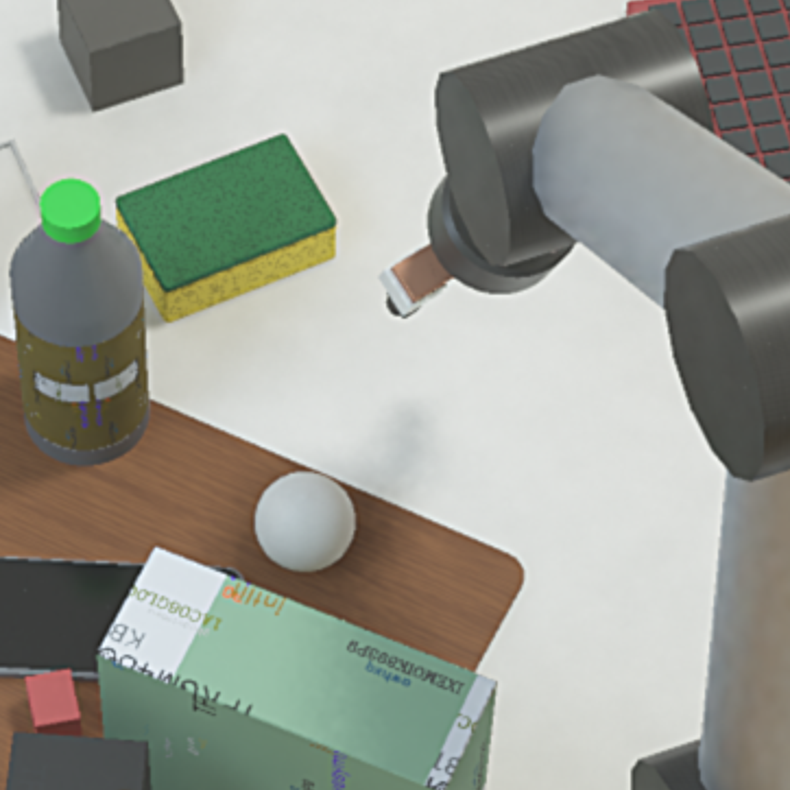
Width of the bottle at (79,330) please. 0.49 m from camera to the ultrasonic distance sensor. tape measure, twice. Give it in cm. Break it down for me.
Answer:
Distance from the camera ≈ 183.6 cm
Edge pixels: (16, 325), (142, 318)
Apparent span = √((142 - 16)² + (325 - 318)²) = 126 px
Focal length ≈ 3630 px
Real span = distance from the camera × apparent span / focal length = 183.6 × 126 / 3630 = 6.4 cm
